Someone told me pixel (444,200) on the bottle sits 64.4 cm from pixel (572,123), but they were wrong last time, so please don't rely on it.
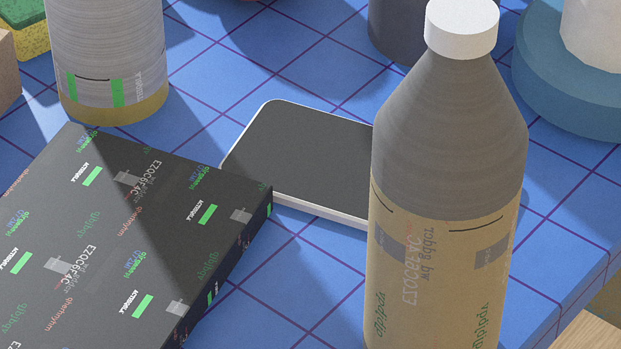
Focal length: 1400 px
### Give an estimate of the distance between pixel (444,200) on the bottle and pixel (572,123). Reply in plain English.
Around 25.6 cm.

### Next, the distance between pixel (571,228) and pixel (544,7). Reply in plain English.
Straight line: 16.3 cm.

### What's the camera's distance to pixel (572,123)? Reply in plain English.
About 83.1 cm.

